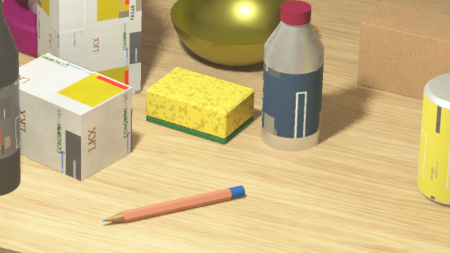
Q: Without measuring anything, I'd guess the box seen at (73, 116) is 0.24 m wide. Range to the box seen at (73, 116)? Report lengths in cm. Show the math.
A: Real span ≈ 10.8 cm
Edges: (20, 116), (131, 118)
Span in pixels = √((131 − 20)² + (118 − 116)²) = 111 px
Focal length ≈ 2260 px
Distance from the camera = focal length × real span ÷ span in pixels = 2260 × 10.8 ÷ 111 = 219.9 cm
